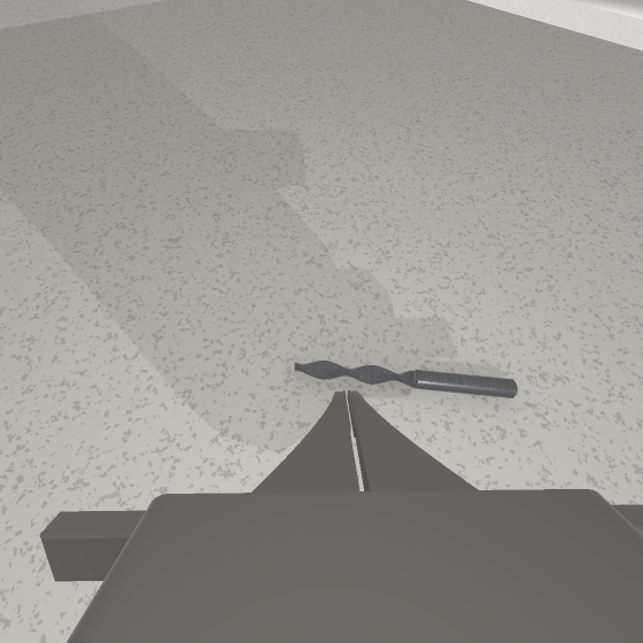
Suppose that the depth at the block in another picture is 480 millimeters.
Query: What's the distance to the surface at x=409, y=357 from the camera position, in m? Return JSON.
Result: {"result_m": 0.154}
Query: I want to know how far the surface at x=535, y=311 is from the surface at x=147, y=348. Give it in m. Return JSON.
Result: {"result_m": 0.199}
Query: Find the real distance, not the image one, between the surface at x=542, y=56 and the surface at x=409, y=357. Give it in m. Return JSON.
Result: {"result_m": 0.438}
